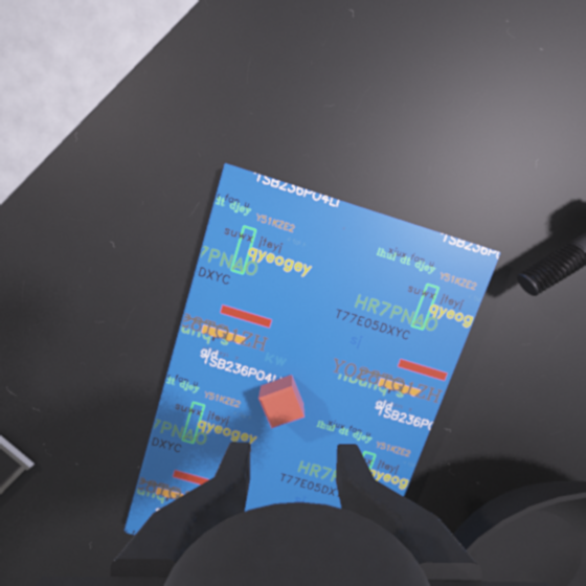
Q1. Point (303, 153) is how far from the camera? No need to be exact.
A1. 22 centimetres

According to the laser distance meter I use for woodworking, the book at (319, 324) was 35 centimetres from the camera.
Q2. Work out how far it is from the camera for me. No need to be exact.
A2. 35 centimetres

